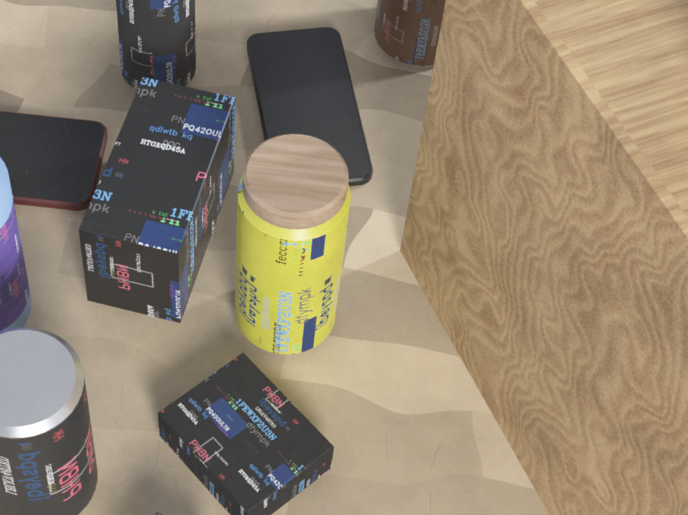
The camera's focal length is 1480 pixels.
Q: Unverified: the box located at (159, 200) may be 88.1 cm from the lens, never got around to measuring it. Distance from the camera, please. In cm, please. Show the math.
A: True size ~ 14.7 cm
Edges: (118, 307), (195, 88)
Apparent size = sqrt((195 - 118)**2 + (307 - 88)**2) = 232 px
Distance = focal length * true size / apparent size = 1480 * 14.7 / 232 = 93.8 cm
